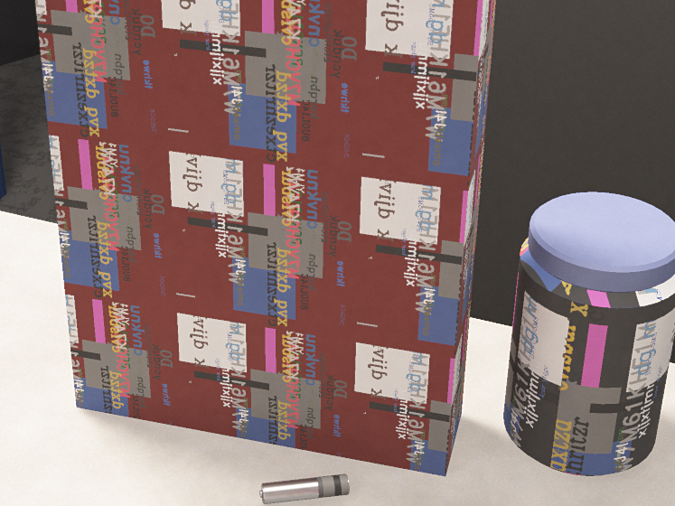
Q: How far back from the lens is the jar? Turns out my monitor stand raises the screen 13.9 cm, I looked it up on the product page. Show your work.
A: Real size ≈ 14.4 cm
Endpoints: (580, 474), (609, 194)
Size in pixels = √((609 − 580)² + (474 − 194)²) = 281 px
Focal length ≈ 1310 px
Depth = focal length × real size / size in pixels = 1310 × 14.4 / 281 = 67.1 cm
